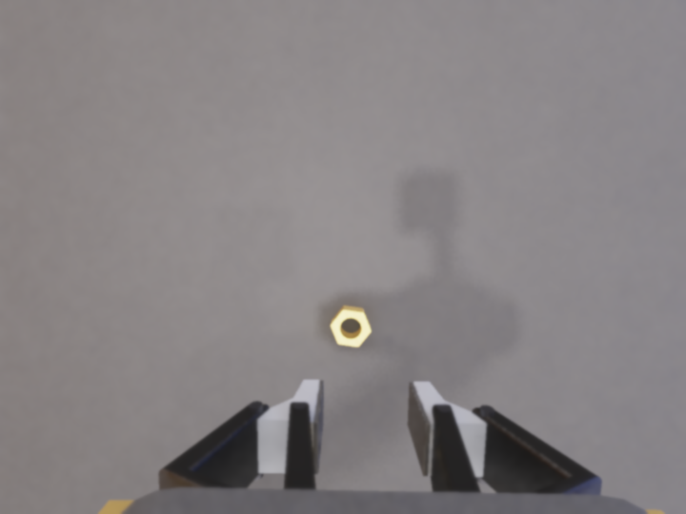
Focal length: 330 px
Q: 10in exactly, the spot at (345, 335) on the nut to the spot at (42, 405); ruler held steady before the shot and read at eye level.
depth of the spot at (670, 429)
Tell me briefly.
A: The z-distance from the camera to the spot at (670, 429) is 10in.
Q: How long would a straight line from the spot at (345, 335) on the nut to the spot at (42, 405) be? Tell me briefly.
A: The distance from the spot at (345, 335) on the nut to the spot at (42, 405) is 10in.
